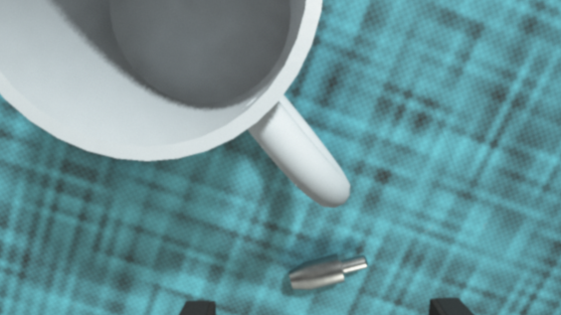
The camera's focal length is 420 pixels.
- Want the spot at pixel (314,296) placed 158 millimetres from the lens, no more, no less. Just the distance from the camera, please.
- 182 millimetres
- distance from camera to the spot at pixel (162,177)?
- 168 millimetres
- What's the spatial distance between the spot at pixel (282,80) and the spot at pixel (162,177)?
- 101 millimetres
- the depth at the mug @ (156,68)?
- 154 millimetres
